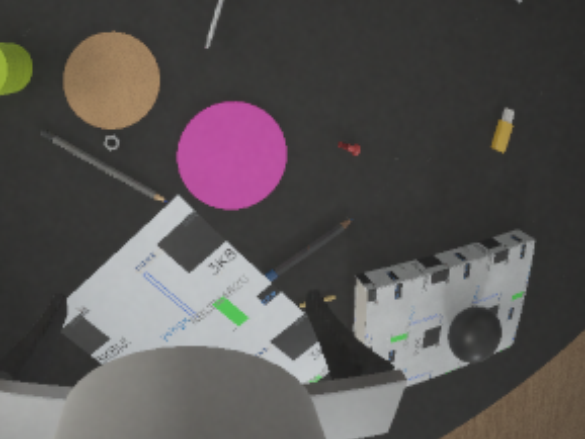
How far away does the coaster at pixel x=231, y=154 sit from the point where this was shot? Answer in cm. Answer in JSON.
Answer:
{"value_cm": 38.9}
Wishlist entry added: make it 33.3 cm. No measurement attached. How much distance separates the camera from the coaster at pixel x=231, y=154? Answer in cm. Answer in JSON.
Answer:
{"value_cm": 38.9}
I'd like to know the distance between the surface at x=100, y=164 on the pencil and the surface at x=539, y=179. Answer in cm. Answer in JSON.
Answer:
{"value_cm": 53.1}
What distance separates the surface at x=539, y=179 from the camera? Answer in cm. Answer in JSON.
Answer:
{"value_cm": 51.2}
